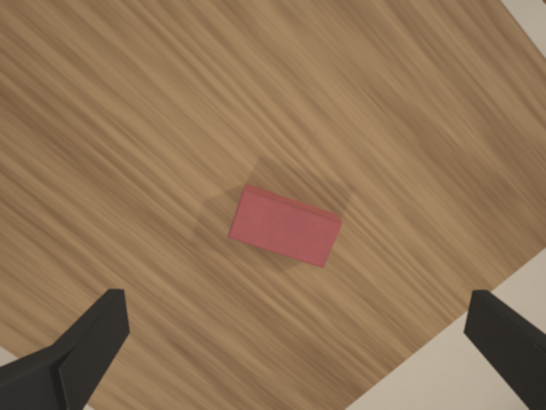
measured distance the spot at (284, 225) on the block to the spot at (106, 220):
13 cm
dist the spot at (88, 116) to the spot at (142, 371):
20 cm
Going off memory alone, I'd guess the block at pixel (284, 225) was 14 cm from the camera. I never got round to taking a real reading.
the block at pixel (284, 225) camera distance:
21 cm
